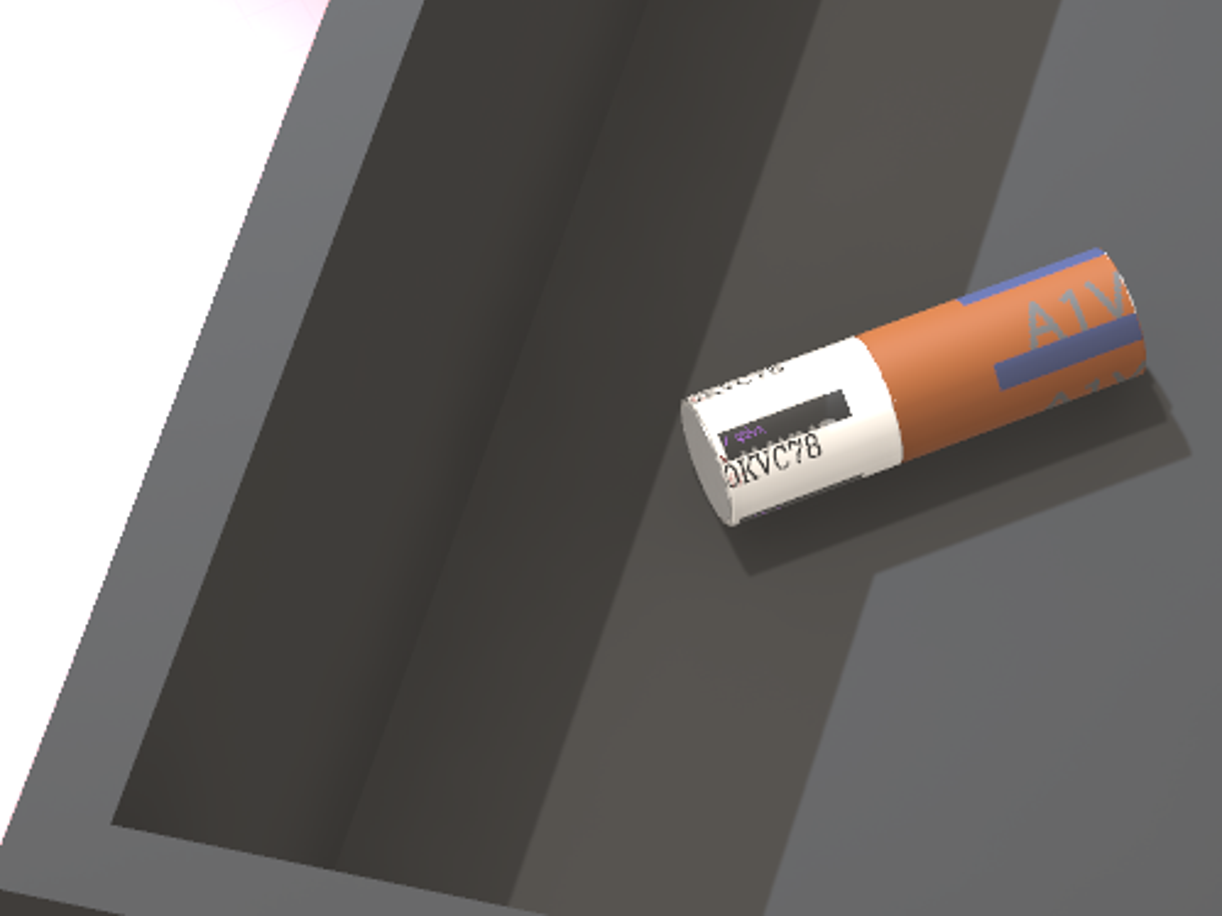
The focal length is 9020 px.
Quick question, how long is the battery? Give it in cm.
7

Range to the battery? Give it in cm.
139

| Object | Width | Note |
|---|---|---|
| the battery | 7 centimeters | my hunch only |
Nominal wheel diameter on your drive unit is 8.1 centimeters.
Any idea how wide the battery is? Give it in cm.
2

